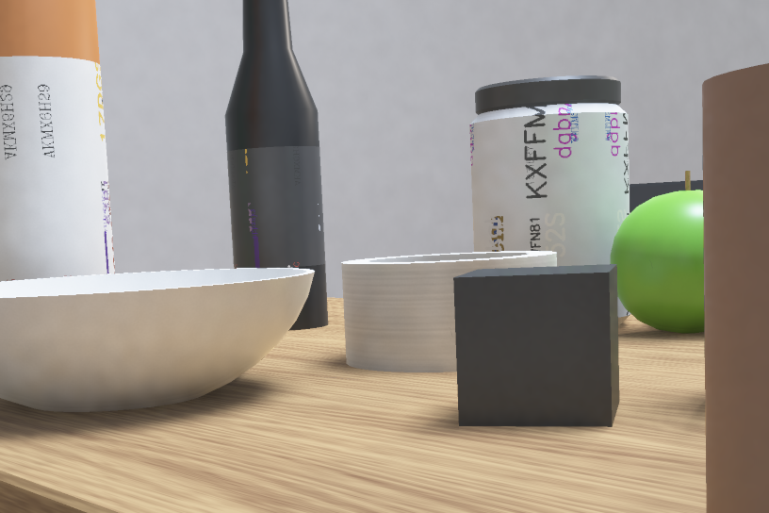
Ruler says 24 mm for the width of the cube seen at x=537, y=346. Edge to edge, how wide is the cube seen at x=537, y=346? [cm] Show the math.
Actual size = 2.4 cm (from the question)
There's nothing to calculate: the width is 2.4 cm.
